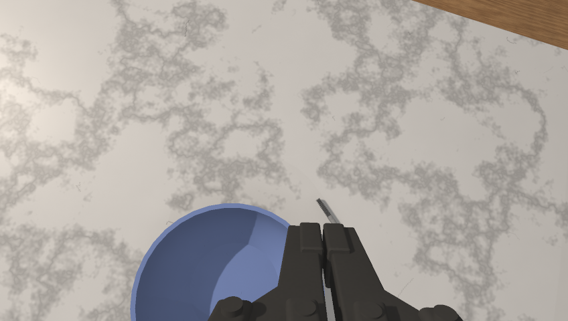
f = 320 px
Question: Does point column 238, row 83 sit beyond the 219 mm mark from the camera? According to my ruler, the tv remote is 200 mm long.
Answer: Yes

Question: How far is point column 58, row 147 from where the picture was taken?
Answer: 250 mm

